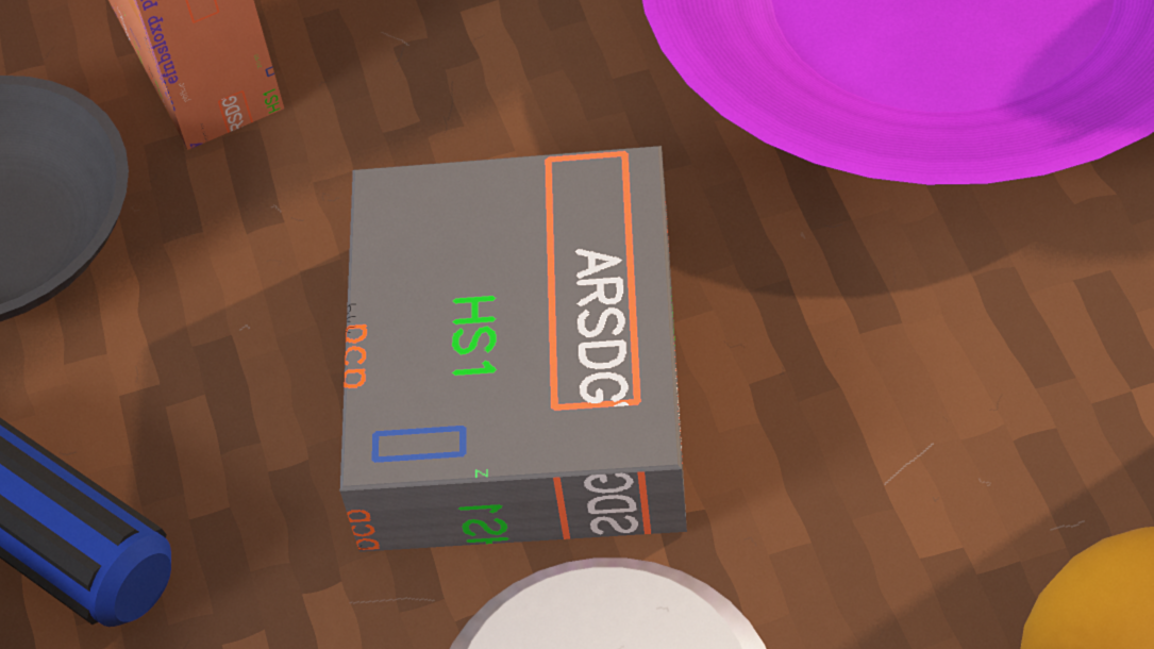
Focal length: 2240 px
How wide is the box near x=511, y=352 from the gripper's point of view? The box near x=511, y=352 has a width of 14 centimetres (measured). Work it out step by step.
Actual span = 14.0 cm (as stated)
Answer: 14.0 cm
